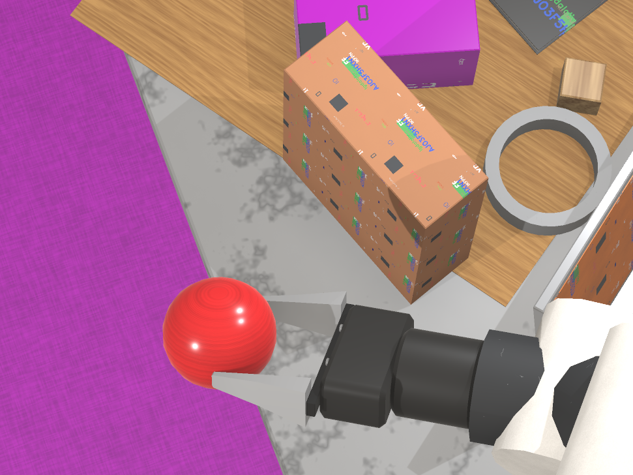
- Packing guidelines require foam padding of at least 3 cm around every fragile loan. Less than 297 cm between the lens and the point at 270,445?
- yes
